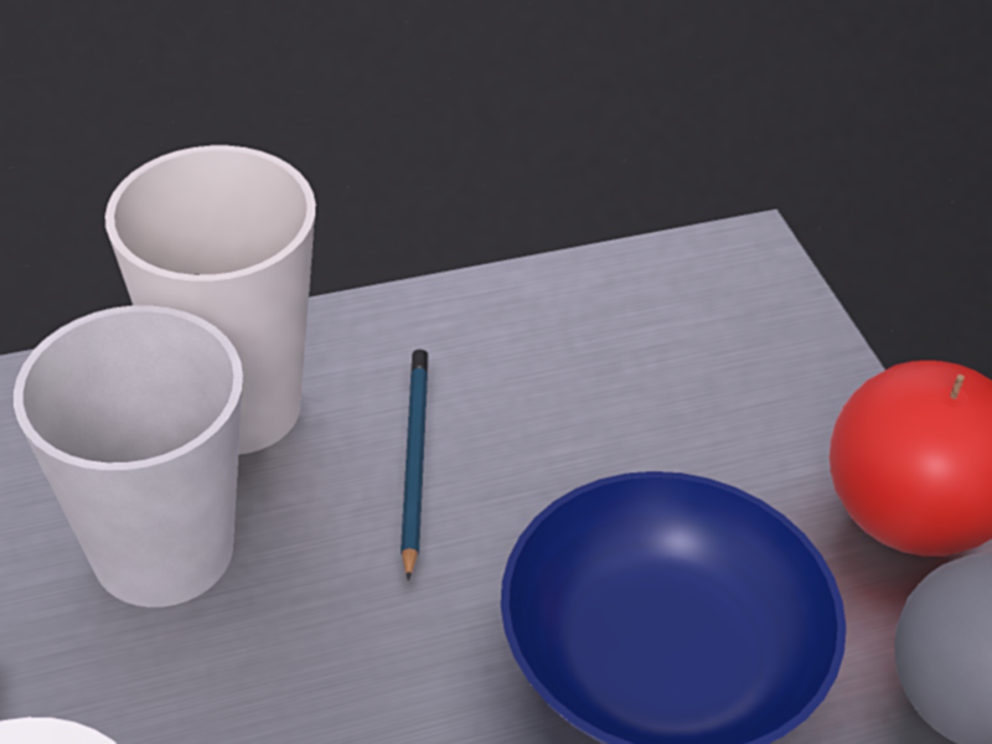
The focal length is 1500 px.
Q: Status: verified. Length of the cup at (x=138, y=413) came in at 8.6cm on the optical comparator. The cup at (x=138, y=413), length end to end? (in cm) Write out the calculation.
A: Physical span ≈ 8.6 cm (from the question)
Answer: 8.6 cm
